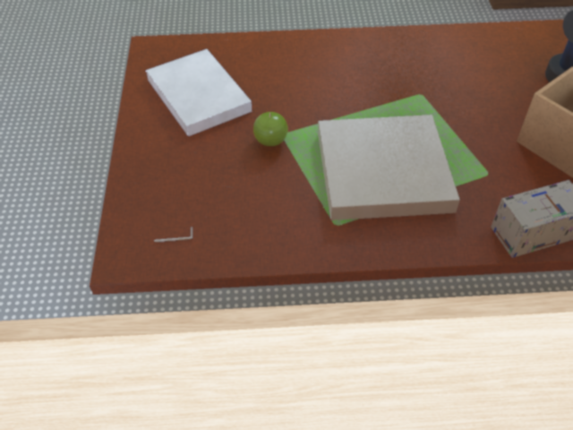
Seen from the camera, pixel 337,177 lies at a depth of 113.4 cm.
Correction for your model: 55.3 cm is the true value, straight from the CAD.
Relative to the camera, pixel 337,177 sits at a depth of 55.3 cm.
